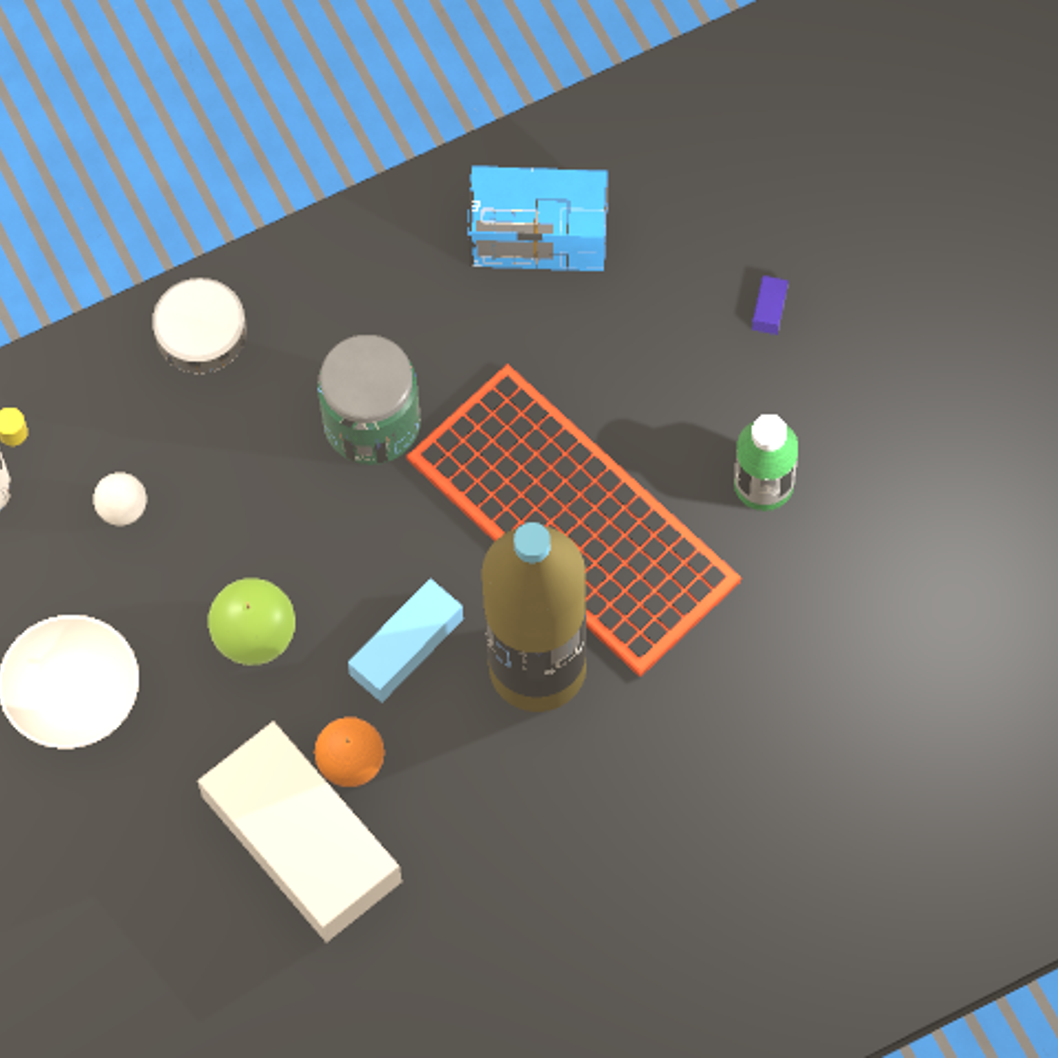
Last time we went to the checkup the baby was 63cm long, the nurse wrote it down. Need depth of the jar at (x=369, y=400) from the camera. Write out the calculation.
Real size ≈ 8.9 cm
Endpoints: (320, 406), (418, 392)
Size in pixels = √((418 - 320)² + (406 - 392)²) = 99 px
Focal length ≈ 4040 px
Depth = focal length · real size / size in pixels = 4040 · 8.9 / 99 = 363.2 cm
